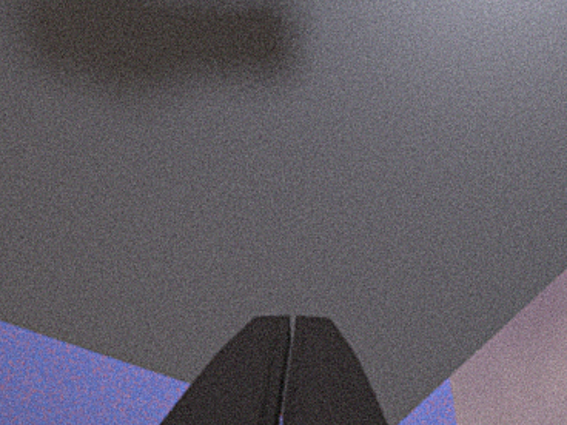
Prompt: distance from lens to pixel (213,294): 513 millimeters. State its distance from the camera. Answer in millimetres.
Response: 513

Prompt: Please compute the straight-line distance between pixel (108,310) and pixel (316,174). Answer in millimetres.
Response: 274

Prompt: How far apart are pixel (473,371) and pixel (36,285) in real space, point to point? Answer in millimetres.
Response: 612

